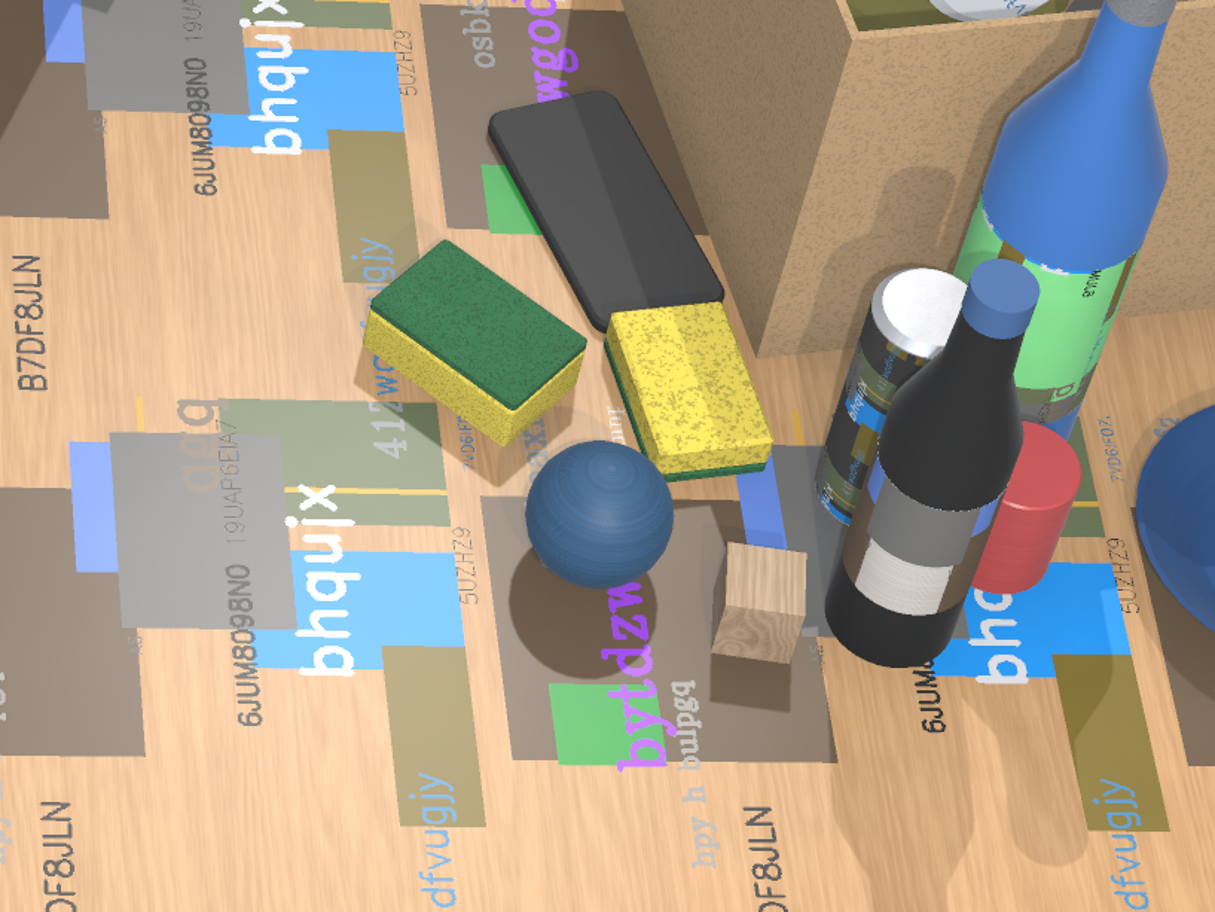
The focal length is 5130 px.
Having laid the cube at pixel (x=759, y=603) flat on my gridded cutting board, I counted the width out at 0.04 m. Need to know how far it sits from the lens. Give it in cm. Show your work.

Real size ~ 4.0 cm (from the question)
Endpoints: (712, 596), (804, 609)
Size in the image = sqrt((804 - 712)**2 + (609 - 596)**2) = 93 px
Distance = focal length * real size / size in the image = 5130 * 4.0 / 93 = 220.6 cm
